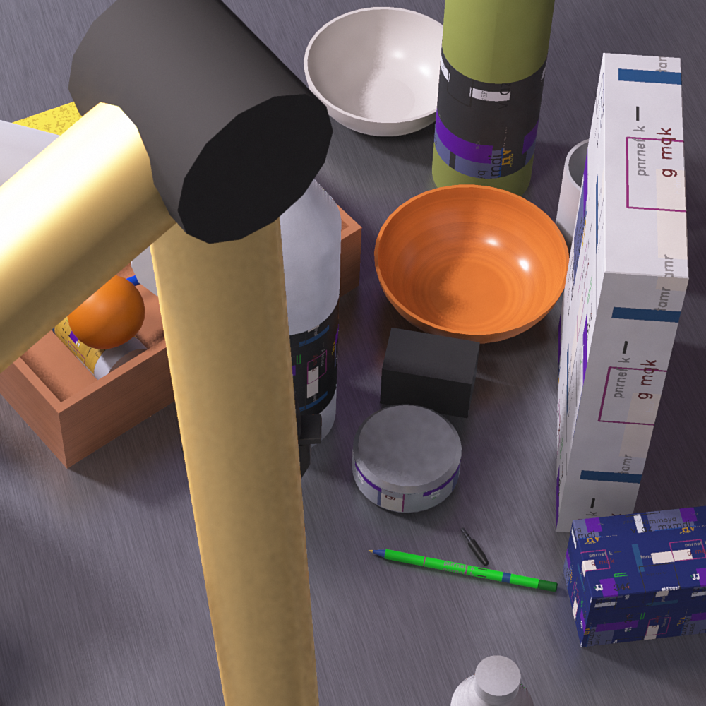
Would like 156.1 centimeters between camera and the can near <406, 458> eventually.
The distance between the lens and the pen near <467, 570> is 160 centimeters.
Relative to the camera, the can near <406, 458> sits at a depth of 162.7 centimeters.
